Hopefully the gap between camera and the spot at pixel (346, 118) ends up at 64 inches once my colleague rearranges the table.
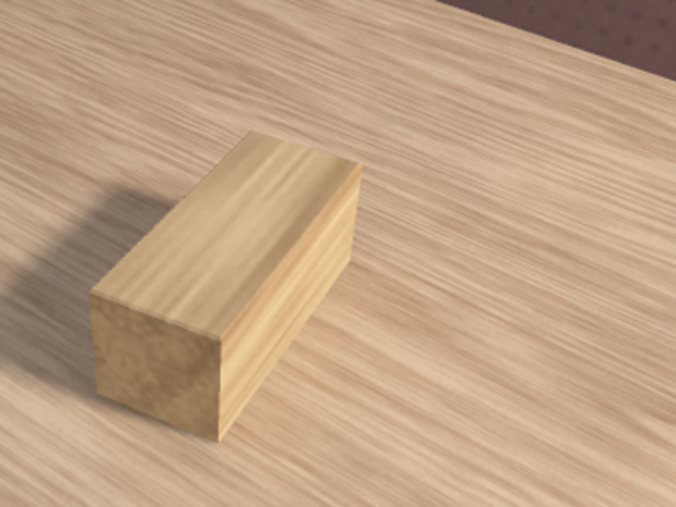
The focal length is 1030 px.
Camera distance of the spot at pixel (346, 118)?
Around 11.4 inches.
